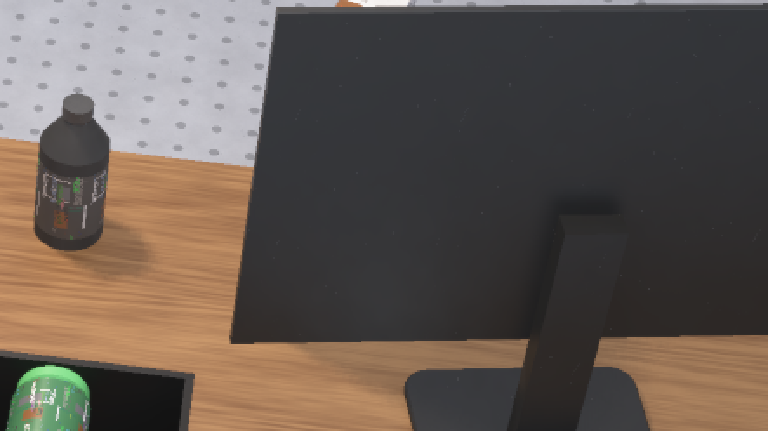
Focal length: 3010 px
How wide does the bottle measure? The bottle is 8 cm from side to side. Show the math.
Physical size = 8.0 cm, as given
Answer: 8.0 cm
